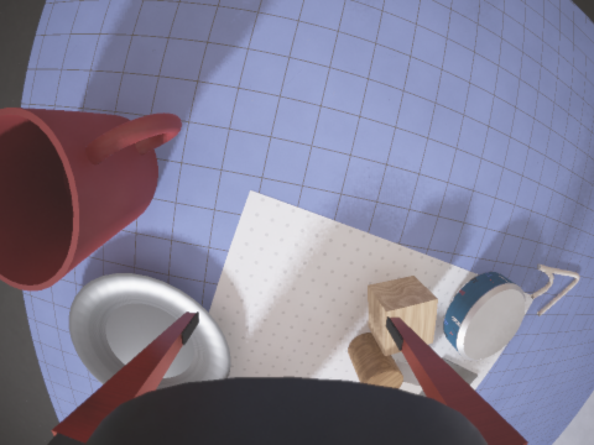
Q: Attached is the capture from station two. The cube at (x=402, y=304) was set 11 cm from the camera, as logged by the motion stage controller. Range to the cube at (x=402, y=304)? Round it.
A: Measured from the camera, the cube at (x=402, y=304) is 11 cm away.
